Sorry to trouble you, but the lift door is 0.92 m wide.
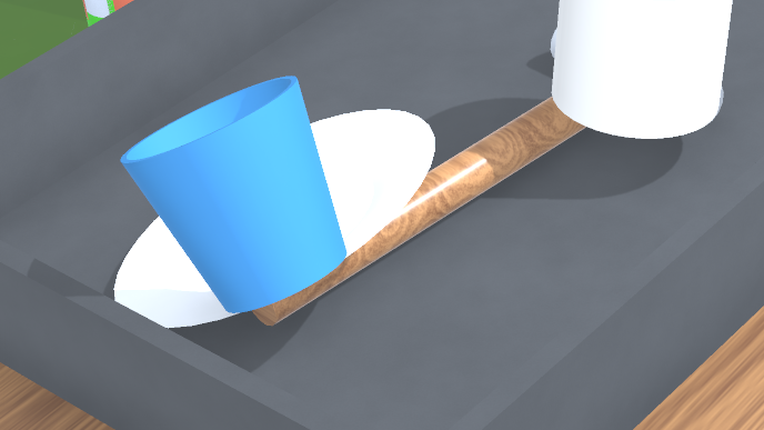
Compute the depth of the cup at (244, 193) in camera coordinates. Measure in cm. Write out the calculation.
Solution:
True size ≈ 7.6 cm
Edge pixels: (174, 236), (321, 163)
Size in the image = √((321 - 174)² + (236 - 163)²) = 164 px
Focal length ≈ 2070 px
Depth = focal length · true size / size in the image = 2070 · 7.6 / 164 = 95.9 cm
